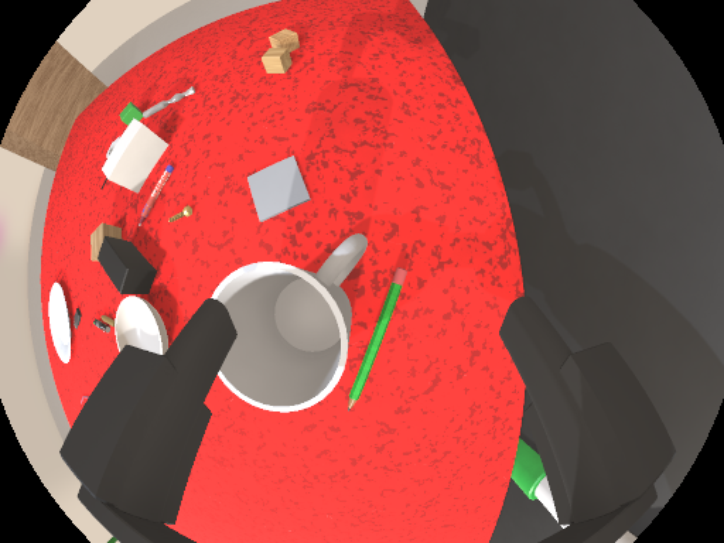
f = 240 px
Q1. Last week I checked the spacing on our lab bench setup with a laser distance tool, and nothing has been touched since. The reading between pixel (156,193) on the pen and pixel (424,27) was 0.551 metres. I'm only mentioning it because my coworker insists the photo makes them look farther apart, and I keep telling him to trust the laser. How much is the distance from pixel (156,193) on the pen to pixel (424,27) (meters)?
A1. 0.551

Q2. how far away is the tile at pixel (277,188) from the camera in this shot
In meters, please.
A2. 0.243

